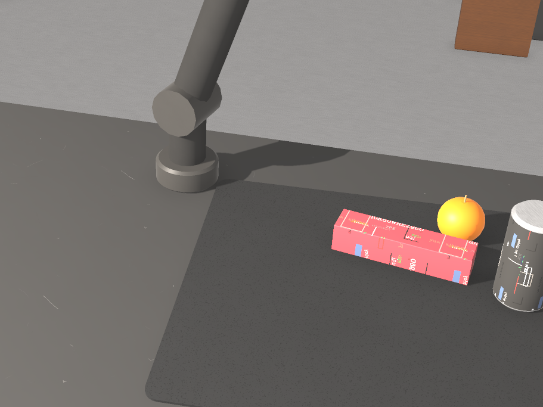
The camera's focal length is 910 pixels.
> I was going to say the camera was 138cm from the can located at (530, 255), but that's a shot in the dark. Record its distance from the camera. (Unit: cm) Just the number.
104.5
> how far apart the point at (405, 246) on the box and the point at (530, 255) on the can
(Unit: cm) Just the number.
15.7
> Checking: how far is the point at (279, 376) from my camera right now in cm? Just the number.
98.3
